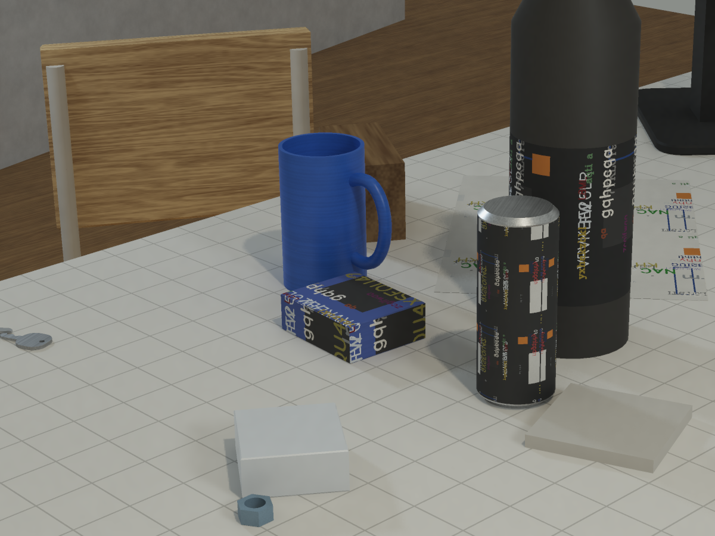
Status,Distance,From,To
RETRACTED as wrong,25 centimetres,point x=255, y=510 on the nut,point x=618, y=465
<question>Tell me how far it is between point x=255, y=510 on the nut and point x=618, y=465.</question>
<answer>22.9 centimetres</answer>
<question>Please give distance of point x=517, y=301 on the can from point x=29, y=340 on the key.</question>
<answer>37.5 centimetres</answer>
